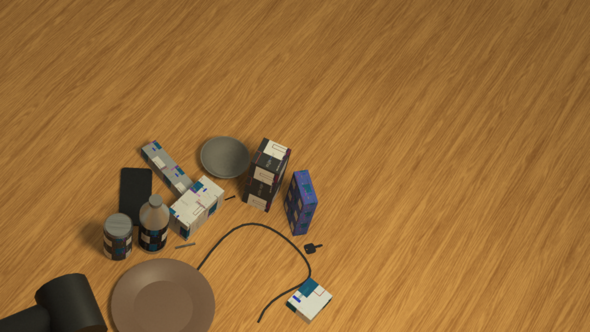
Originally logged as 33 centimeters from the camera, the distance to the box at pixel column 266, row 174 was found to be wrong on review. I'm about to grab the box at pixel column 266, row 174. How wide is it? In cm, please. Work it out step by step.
Depth ≈ 233.3 cm
Edge pixels: (248, 170), (282, 180)
Apparent span = √((282 − 248)² + (180 − 170)²) = 35 px
Focal length ≈ 990 px
Physical span = depth × apparent span ÷ focal length = 233.3 × 35 ÷ 990 = 8.2 cm
